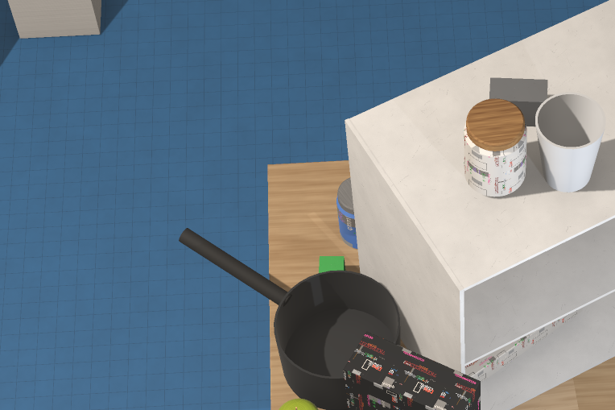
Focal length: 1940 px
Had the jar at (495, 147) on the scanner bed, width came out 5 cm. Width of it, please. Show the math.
Real span ~ 5.0 cm (your figure)
Answer: 5.0 cm
